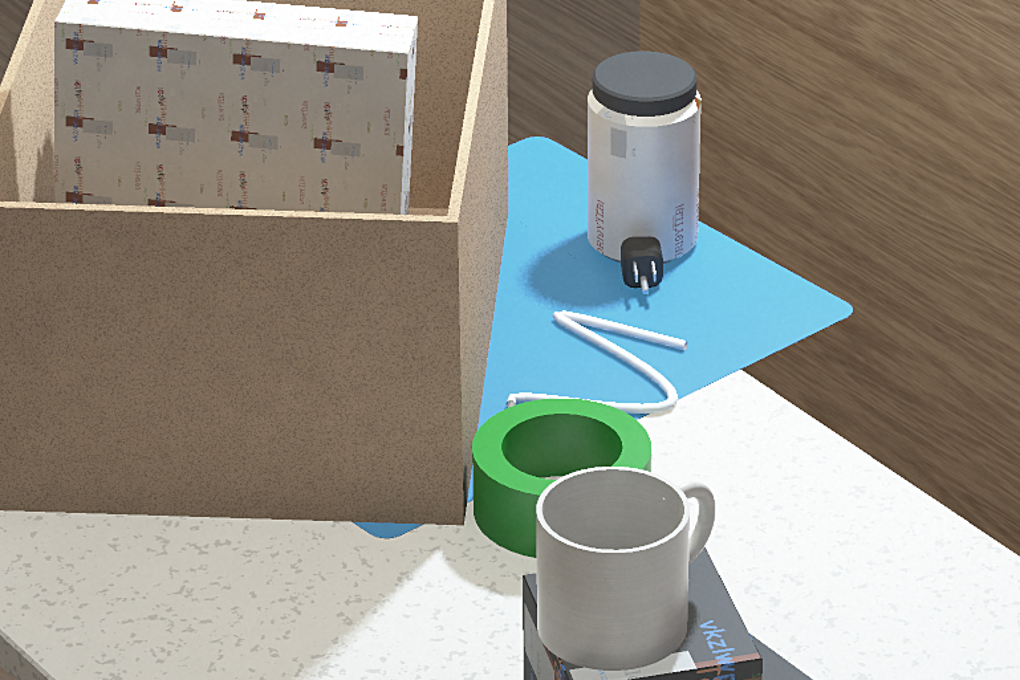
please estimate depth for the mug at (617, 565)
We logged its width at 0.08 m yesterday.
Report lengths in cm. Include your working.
True span = 8.0 cm (as stated)
Edges: (537, 568), (687, 568)
Span in the image = 687 - 537 = 150 px
Focal length ≈ 3700 px
Depth = focal length * true span / span in the image = 3700 * 8.0 / 150 = 197.3 cm
